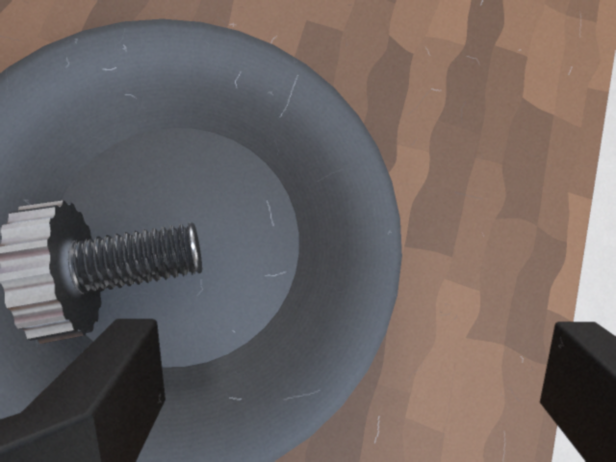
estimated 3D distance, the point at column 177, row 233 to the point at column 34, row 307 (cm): 4
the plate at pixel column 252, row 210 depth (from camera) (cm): 15
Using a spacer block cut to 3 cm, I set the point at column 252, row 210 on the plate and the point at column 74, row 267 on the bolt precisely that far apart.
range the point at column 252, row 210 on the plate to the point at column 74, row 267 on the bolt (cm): 3
